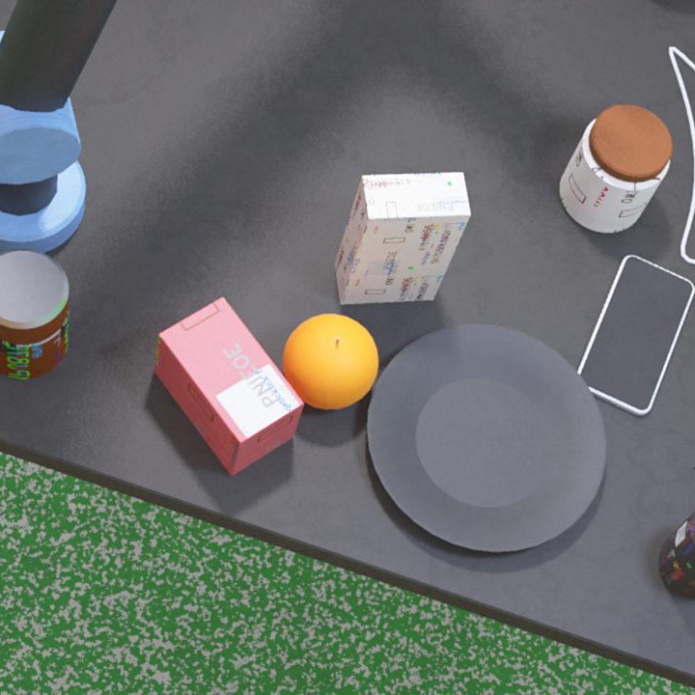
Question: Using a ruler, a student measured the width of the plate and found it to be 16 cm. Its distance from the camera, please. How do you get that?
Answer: True span ≈ 16.0 cm (given)
Endpoints: (401, 351), (572, 523)
Apparent span = √((572 − 401)² + (523 − 351)²) = 243 px
Focal length ≈ 1710 px
Depth = focal length × true span / apparent span = 1710 × 16.0 / 243 = 112.6 cm
